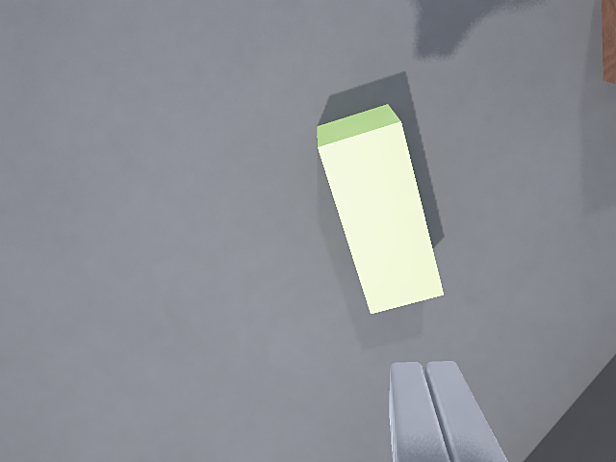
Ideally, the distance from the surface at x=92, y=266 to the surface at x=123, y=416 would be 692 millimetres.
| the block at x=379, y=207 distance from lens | 203 millimetres |
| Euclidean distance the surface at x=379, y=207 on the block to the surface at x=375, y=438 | 166 millimetres |
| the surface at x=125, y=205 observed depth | 243 millimetres |
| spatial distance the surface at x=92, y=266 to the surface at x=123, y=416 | 99 millimetres |
